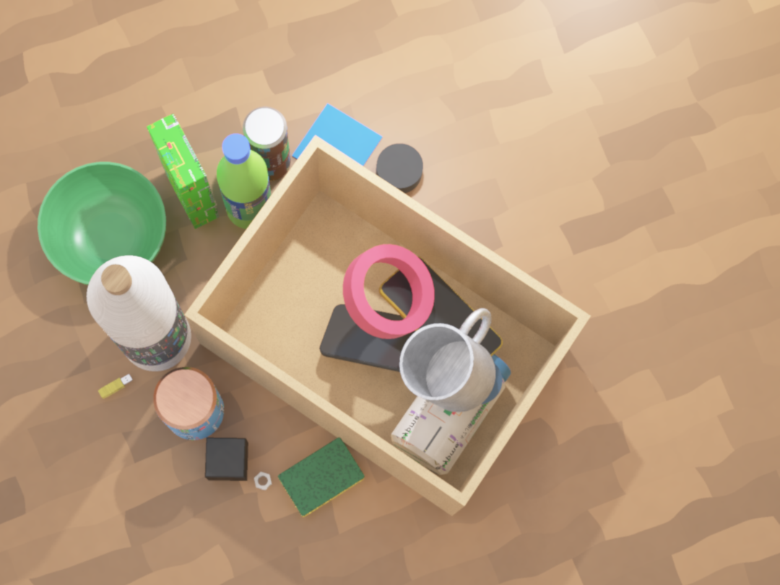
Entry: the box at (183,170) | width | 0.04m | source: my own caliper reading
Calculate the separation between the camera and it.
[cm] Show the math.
Real size = 4.0 cm (given)
Edges: (169, 178), (198, 163)
Size in pixels = sqrt((198 - 169)^2 + (178 - 163)^2) = 33 px
Focal length: about 1340 px
Distance from the camera = focal length * real size / size in pixels = 1340 * 4.0 / 33 = 162.4 cm
